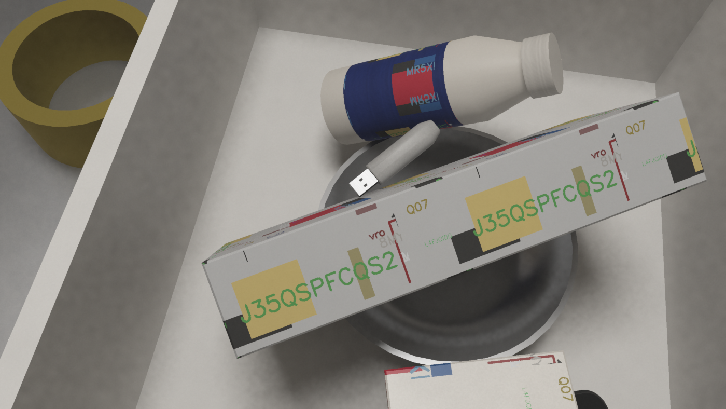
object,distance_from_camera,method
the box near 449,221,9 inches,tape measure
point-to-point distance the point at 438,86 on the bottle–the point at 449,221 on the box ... 4 inches
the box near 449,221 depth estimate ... 9 inches
